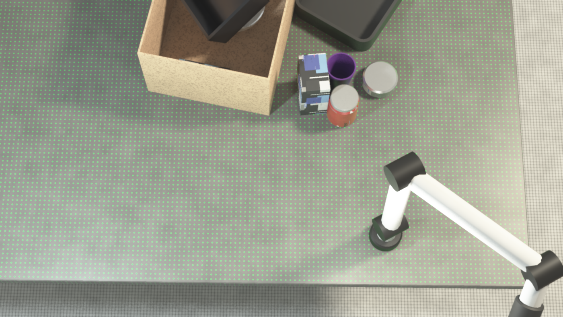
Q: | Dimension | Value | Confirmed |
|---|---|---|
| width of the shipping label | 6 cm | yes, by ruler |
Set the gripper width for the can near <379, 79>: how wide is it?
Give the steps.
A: Distance: about 243.9 cm
Endpoints: (362, 73), (396, 84)
Size in pixels = sqrt((396 - 362)^2 + (84 - 73)^2) = 36 px
Focal length: about 1020 px
Physical size = distance * size in pixels / focal length = 243.9 * 36 / 1020 = 8.6 cm
